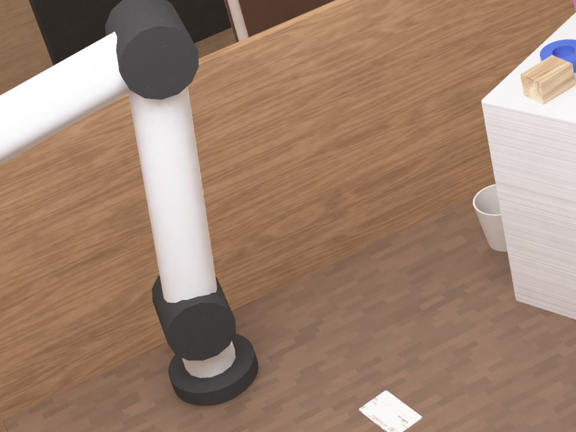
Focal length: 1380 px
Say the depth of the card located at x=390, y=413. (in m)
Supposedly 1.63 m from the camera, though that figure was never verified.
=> 2.02 m
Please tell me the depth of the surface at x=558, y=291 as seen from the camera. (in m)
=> 2.08 m
